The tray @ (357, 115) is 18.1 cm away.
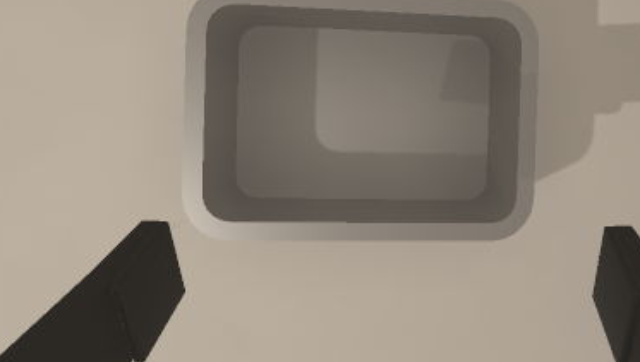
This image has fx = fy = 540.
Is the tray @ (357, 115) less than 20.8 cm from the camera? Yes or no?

yes

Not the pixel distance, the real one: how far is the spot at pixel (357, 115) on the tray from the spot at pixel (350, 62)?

roughly 1.8 cm

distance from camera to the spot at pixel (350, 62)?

roughly 17.9 cm

